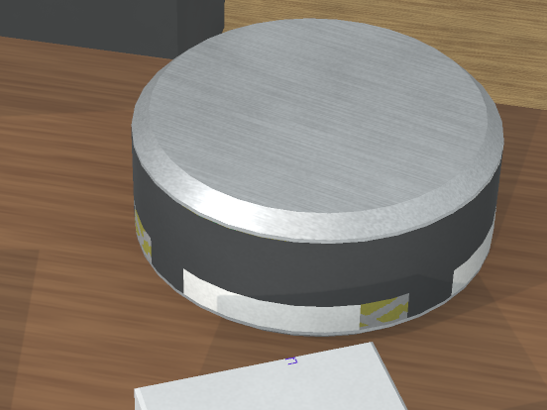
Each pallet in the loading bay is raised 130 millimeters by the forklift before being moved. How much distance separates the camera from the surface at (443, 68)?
421 millimeters.

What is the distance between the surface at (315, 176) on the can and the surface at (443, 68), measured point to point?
53 millimeters.

